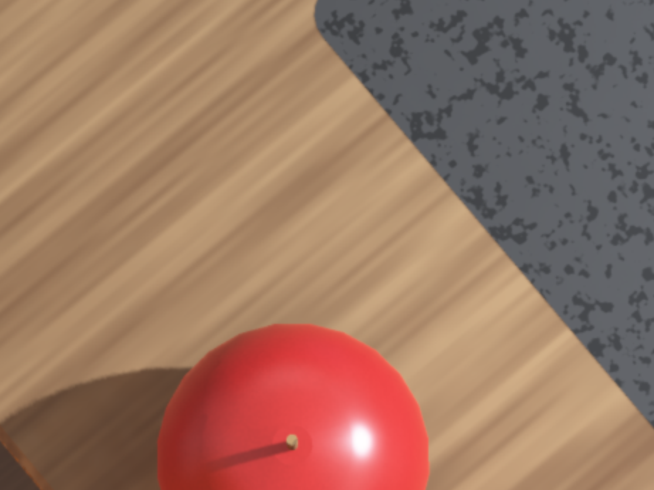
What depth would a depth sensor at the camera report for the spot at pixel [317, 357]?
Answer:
around 92.7cm
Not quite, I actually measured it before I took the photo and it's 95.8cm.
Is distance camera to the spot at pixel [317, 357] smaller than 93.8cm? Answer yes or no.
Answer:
no
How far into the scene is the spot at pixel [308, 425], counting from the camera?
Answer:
around 94.8cm
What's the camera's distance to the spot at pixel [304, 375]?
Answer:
around 95.4cm
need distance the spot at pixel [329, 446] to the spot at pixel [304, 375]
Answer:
around 1.9cm
